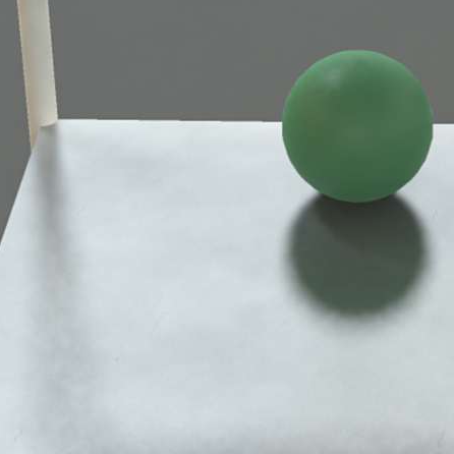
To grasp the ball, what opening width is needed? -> Probably around 5.5 centimeters.
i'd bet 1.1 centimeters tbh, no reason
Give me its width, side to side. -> Somewhere near 5.5 centimeters.
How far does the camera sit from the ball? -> The camera is 68.1 centimeters from the ball.
